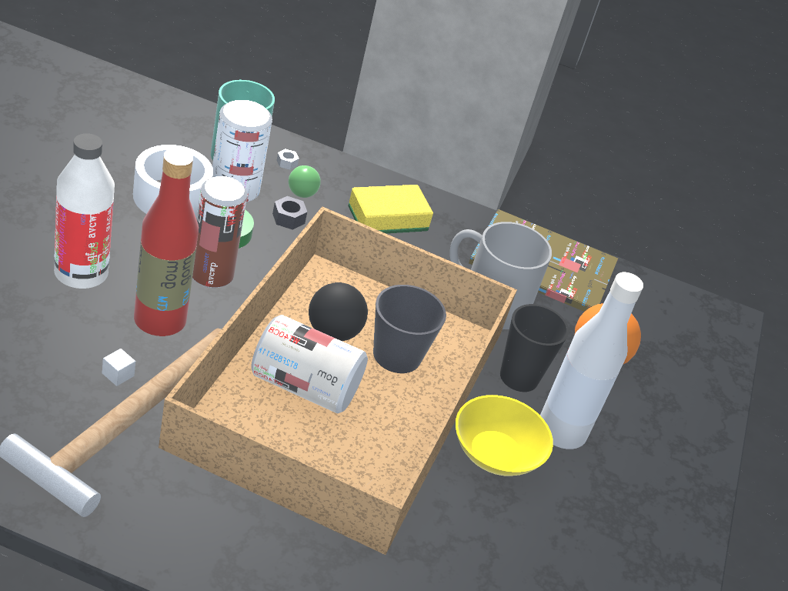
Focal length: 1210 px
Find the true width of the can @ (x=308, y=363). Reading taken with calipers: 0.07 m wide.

0.07 m

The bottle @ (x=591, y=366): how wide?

0.06 m

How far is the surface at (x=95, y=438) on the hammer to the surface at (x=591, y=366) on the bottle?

0.5 m

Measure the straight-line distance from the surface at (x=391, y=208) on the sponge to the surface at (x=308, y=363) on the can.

0.34 m

